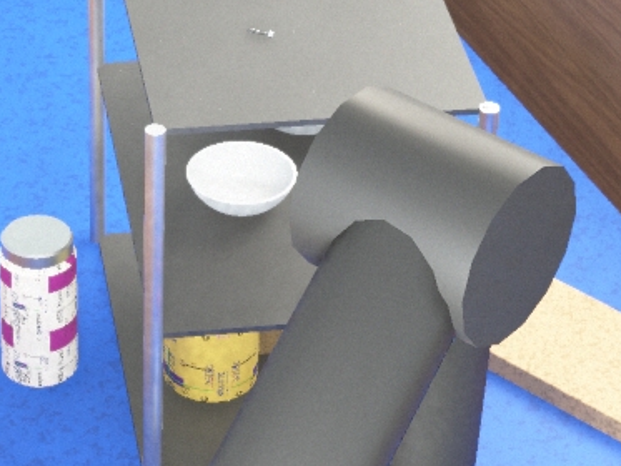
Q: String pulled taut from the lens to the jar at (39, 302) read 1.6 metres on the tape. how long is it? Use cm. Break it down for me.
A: Depth: about 160.0 cm (as stated)
Edges: (36, 215), (40, 386)
Size in pixels = sqrt((40 - 36)^2 + (386 - 215)^2) = 171 px
Focal length: about 2550 px
Physical size = depth * size in pixels / focal length = 160.0 * 171 / 2550 = 10.7 cm
